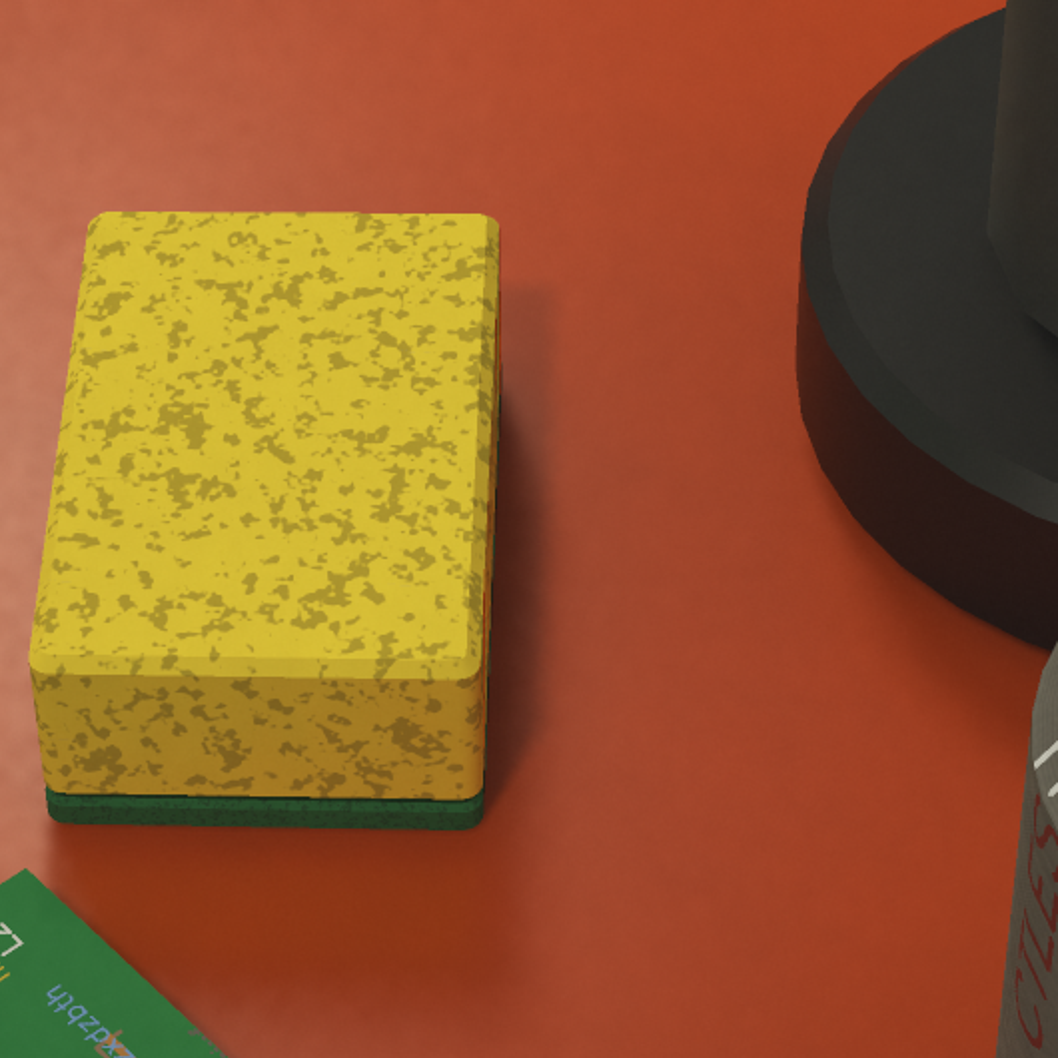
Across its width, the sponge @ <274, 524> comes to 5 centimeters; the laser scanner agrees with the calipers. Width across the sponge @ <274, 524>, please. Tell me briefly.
From what you told me, 5 centimeters.
